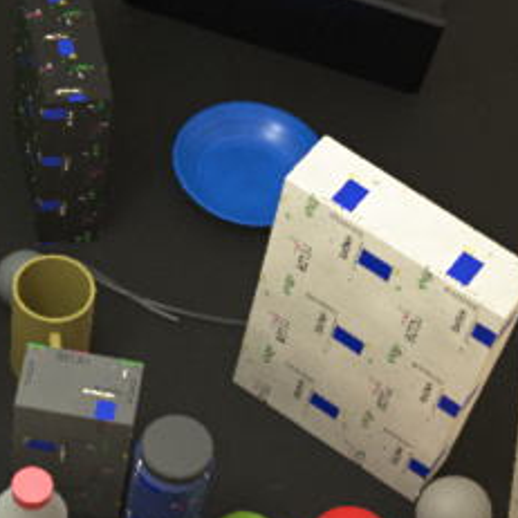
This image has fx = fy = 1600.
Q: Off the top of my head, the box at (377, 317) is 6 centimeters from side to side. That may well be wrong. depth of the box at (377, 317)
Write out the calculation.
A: Actual span: about 20.8 cm
Endpoints: (267, 253), (481, 389)
Span in pixels = sqrt((481 - 267)^2 + (389 - 253)^2) = 254 px
Depth = focal length * actual span / span in pixels = 1600 * 20.8 / 254 = 131.0 cm
